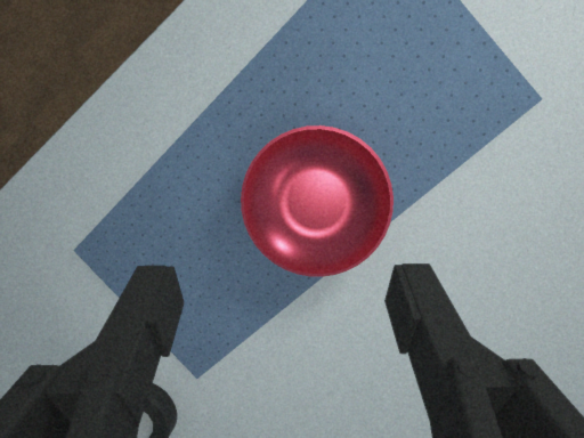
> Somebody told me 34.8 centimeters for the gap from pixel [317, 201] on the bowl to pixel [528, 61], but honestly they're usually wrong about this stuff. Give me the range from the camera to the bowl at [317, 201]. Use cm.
35.9 centimeters
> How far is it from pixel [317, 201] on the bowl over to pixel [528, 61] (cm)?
23.3 centimeters
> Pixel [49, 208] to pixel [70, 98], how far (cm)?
120.4 centimeters
